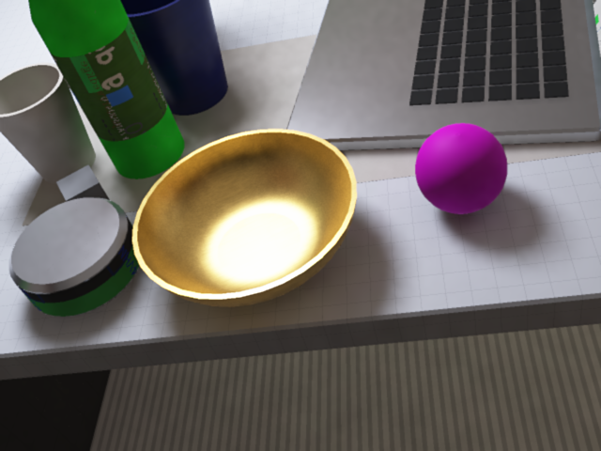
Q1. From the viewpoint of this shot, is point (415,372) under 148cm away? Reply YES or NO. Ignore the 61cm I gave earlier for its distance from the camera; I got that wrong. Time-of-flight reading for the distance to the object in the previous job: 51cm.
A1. YES

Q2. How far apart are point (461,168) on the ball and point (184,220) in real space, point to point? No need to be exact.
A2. 19cm

